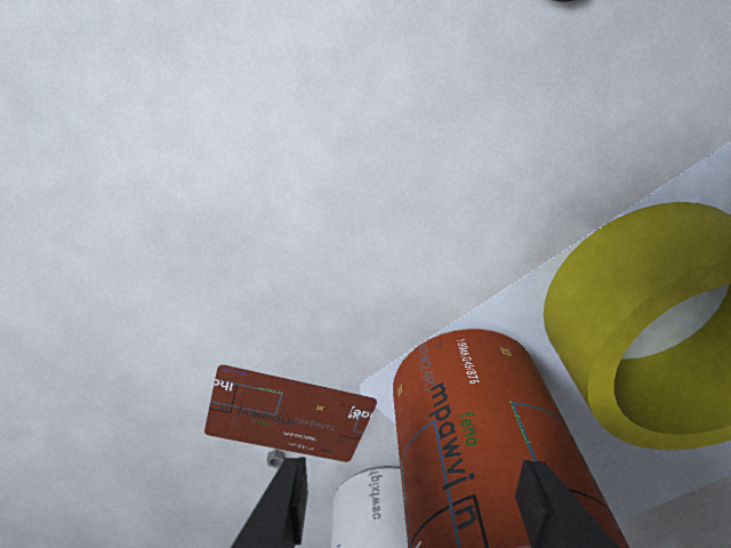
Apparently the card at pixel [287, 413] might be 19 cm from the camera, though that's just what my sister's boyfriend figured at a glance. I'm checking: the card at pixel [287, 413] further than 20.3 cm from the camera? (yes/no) Yes
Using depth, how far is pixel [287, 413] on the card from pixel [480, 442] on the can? 12.1 cm
